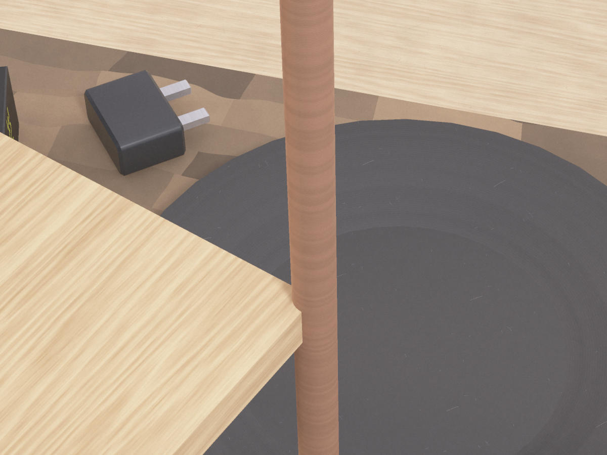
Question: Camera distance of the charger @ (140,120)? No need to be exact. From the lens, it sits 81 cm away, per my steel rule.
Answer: 81 cm

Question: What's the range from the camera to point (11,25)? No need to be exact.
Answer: 182 cm

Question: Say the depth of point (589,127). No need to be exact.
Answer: 170 cm

